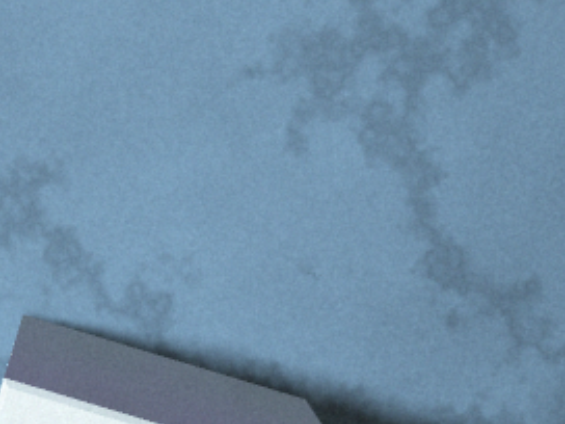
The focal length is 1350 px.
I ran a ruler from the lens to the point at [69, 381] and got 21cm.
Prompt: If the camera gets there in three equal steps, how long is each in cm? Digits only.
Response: 7

